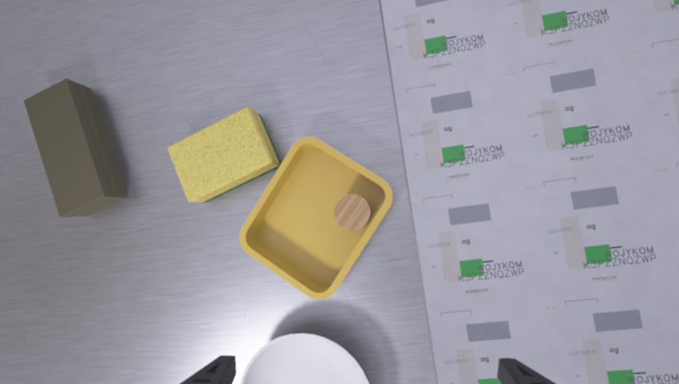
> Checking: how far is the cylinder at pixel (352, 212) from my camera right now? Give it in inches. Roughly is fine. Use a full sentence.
The cylinder at pixel (352, 212) is at a depth of 12 inches.
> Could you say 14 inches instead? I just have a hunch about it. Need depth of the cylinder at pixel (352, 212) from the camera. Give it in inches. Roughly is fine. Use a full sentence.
Along the camera's viewing axis, the cylinder at pixel (352, 212) is 12 inches out.
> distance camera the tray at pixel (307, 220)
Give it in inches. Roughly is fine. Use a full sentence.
The camera depth at the tray at pixel (307, 220) is 14 inches.
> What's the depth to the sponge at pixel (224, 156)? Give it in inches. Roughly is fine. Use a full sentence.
In camera coordinates, the sponge at pixel (224, 156) has a depth of 13 inches.
